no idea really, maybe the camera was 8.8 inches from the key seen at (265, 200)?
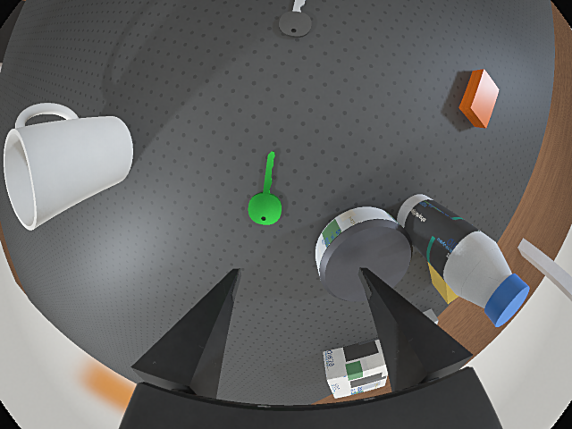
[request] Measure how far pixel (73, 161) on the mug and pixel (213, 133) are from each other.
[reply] Around 4.3 inches, point to point.
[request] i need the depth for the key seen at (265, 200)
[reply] About 6.7 inches.
